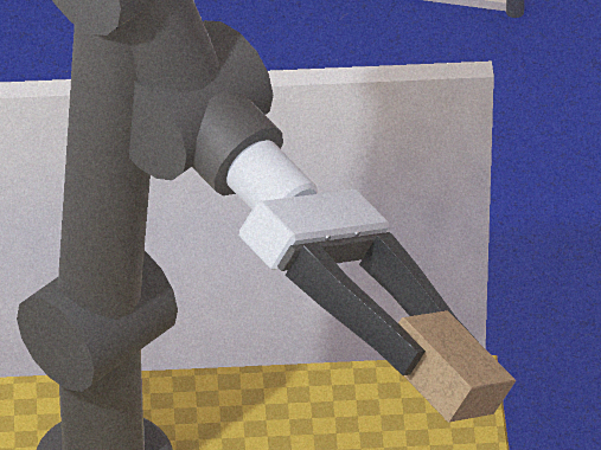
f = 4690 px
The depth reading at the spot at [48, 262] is 13 feet.
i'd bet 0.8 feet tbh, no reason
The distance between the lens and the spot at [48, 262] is 13 feet.
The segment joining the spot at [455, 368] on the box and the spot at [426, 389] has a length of 0.1 feet.
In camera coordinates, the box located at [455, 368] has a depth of 10.7 feet.
